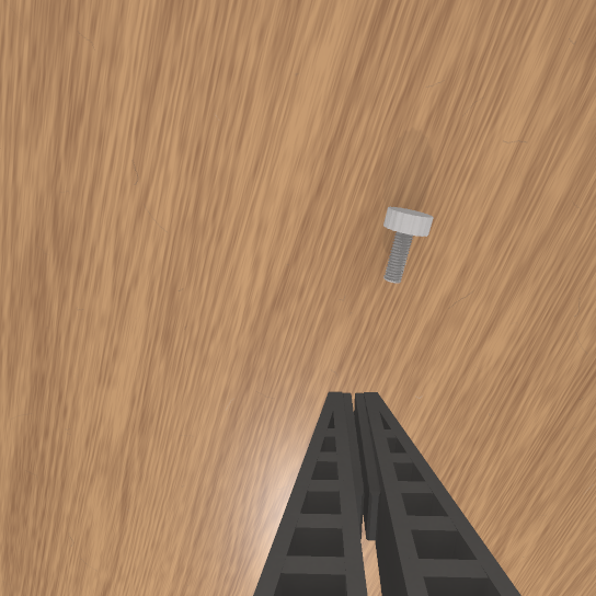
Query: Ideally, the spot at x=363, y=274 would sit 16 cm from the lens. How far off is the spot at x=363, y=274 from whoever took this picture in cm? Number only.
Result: 20.3
